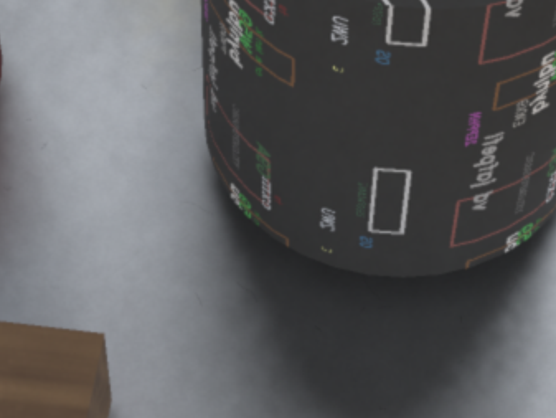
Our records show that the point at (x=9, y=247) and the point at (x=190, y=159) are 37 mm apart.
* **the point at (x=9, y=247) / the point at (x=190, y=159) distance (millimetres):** 37
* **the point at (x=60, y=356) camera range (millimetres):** 312
